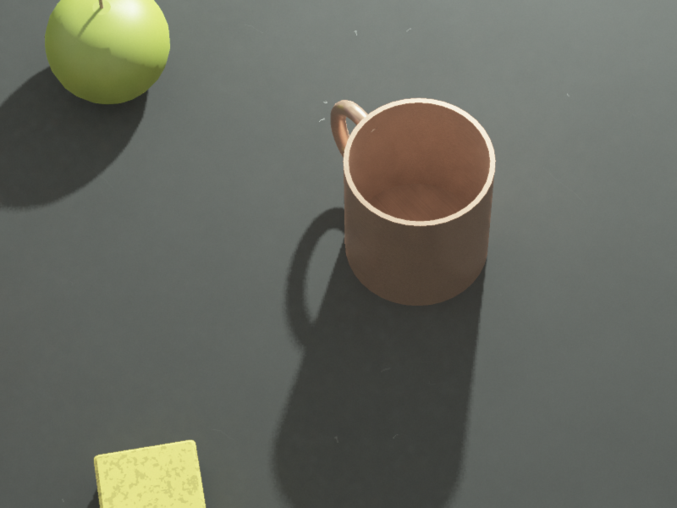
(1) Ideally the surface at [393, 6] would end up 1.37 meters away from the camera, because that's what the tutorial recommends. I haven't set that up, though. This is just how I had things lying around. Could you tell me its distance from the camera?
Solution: 1.53 meters
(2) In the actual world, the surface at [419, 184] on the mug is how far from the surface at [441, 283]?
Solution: 0.09 meters
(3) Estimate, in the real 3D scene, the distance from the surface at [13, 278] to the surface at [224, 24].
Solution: 0.24 meters
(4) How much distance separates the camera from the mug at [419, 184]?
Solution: 1.45 meters
